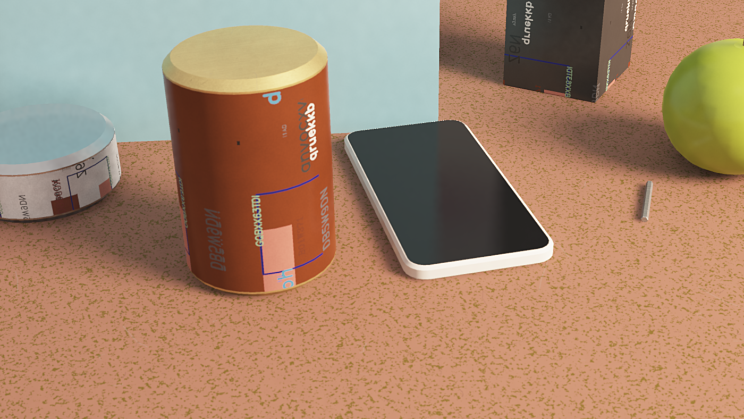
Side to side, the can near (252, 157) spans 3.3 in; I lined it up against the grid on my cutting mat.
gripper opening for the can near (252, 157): 3.3 in.
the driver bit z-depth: 25.8 in.
